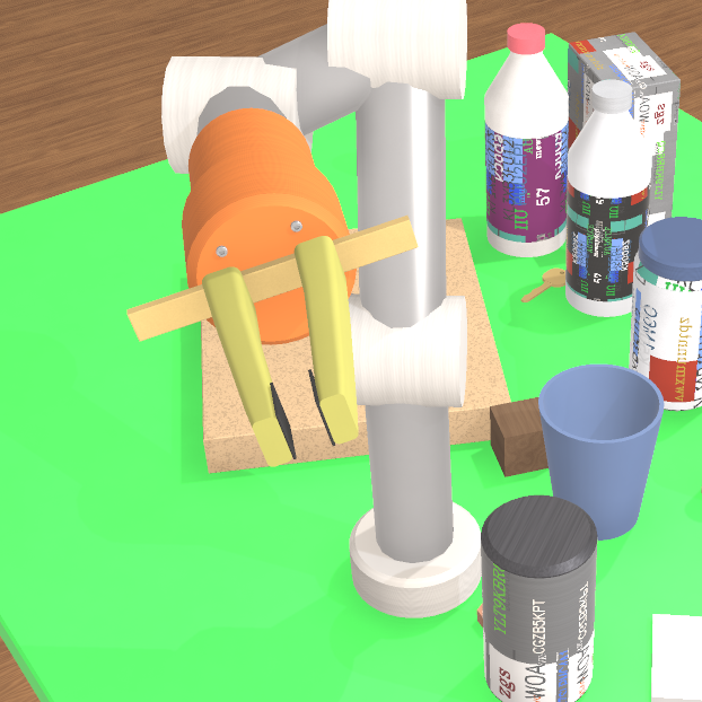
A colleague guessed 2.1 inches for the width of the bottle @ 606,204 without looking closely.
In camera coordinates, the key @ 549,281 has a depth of 50.2 inches.
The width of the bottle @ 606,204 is 2.5 inches.
